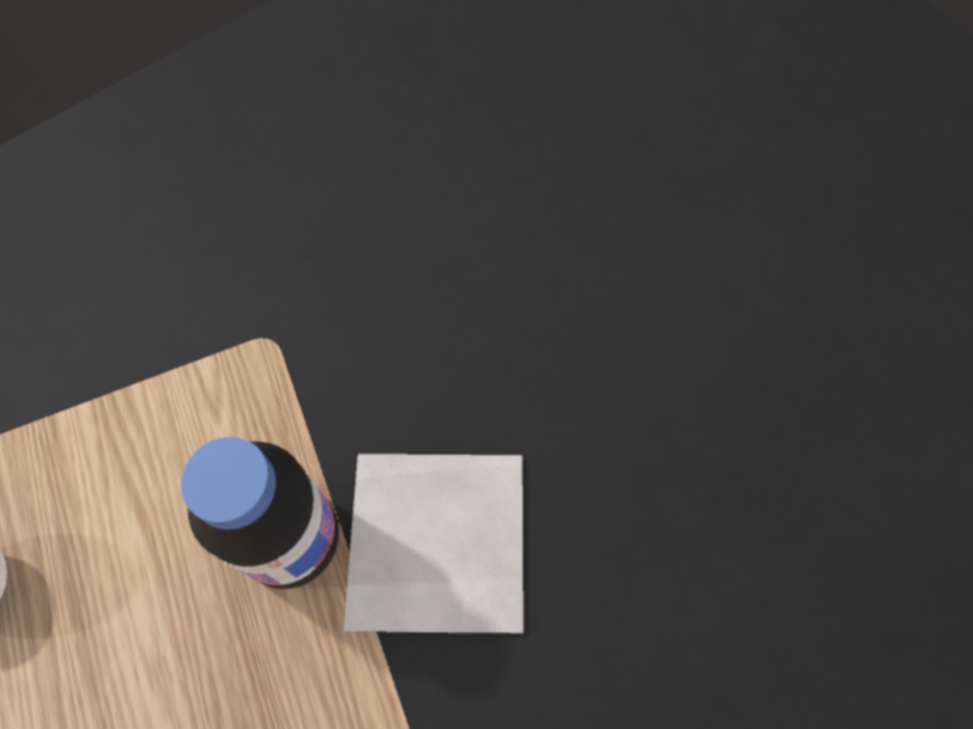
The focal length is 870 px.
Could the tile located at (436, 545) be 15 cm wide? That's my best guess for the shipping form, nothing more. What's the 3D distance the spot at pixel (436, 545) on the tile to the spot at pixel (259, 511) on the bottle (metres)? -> 0.114
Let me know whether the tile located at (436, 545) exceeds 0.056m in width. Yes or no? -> Yes.
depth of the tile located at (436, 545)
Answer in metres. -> 0.398
